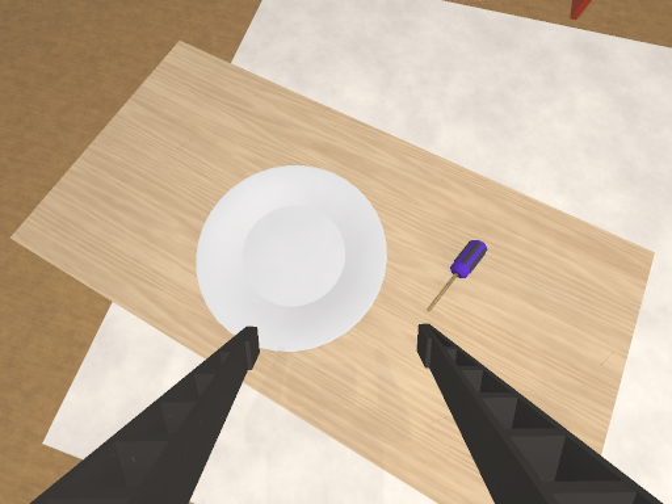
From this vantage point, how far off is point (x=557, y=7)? 1.618 metres
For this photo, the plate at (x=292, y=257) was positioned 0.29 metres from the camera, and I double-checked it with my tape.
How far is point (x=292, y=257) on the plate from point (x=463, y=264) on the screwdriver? 0.184 metres
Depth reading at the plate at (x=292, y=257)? 0.29 metres
